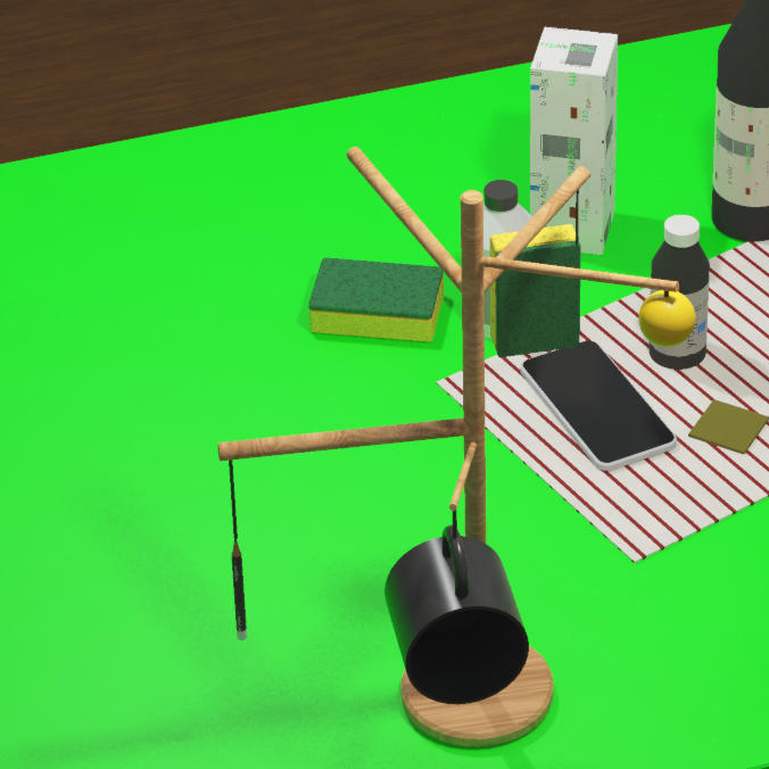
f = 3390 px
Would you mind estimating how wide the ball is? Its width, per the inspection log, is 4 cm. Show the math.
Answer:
Real size ≈ 4.0 cm (as stated)
No estimate is needed, so the answer is 4.0 cm.
